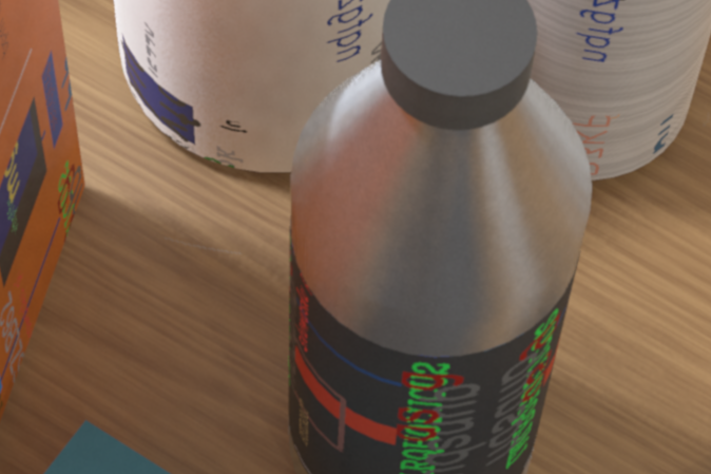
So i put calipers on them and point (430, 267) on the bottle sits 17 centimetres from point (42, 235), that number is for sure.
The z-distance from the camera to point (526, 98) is 50 centimetres.
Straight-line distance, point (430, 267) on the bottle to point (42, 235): 17 centimetres.
